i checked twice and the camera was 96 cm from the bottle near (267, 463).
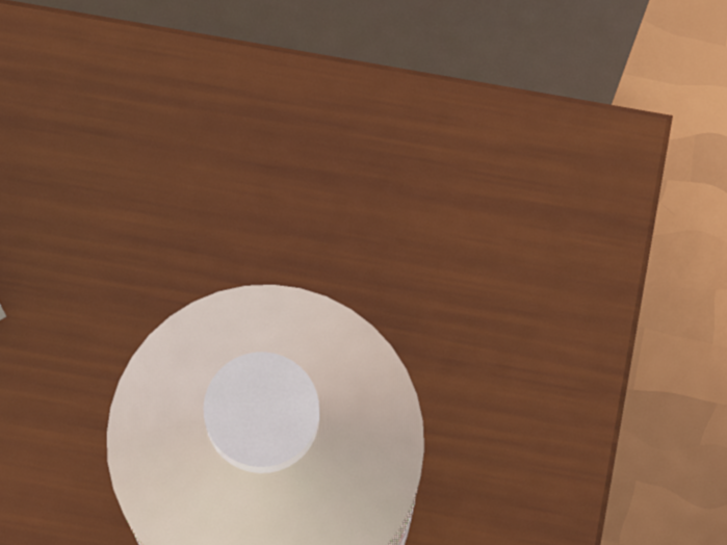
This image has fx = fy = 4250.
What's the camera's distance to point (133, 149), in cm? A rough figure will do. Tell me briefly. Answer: 125 cm from the camera.
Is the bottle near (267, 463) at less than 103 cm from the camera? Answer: yes
